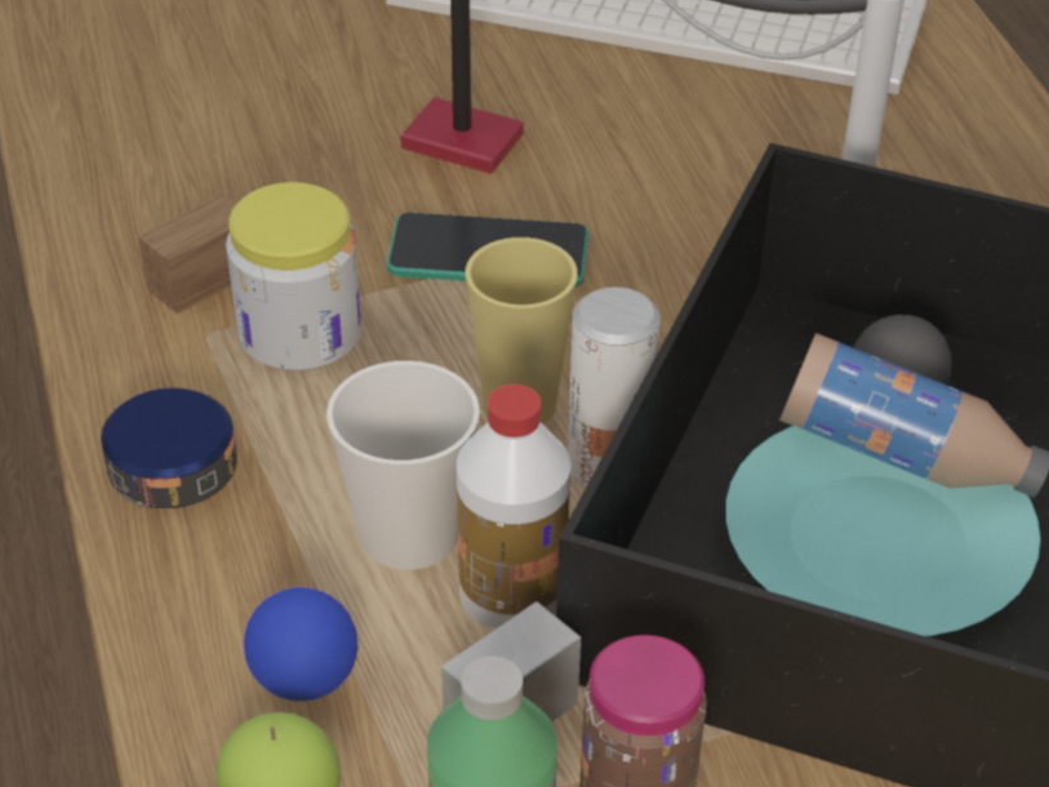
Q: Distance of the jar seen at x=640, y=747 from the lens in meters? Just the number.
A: 1
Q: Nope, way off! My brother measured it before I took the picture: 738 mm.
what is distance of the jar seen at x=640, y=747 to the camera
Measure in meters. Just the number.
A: 0.738
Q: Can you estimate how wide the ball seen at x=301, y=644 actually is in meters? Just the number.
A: 0.048
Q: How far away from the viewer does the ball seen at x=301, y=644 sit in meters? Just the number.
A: 0.818
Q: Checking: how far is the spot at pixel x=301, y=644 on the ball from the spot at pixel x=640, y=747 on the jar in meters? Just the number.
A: 0.163
